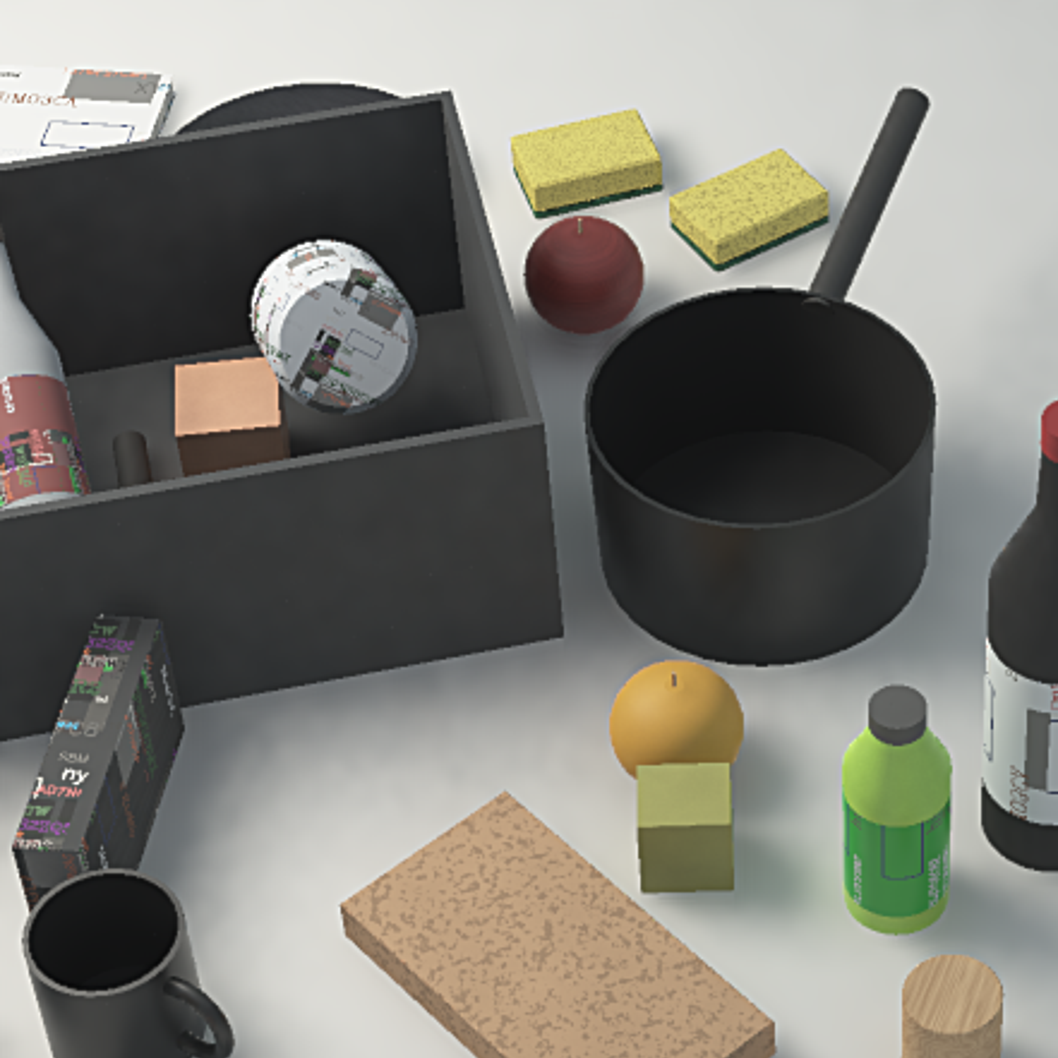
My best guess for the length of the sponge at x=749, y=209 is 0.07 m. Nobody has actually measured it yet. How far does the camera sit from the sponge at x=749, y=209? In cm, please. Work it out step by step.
Actual size ≈ 9.5 cm
Edge pixels: (684, 239), (817, 179)
Apparent size = sqrt((817 - 684)^2 + (239 - 179)^2) = 146 px
Focal length ≈ 3500 px
Distance = focal length * actual size / apparent size = 3500 * 9.5 / 146 = 227.7 cm
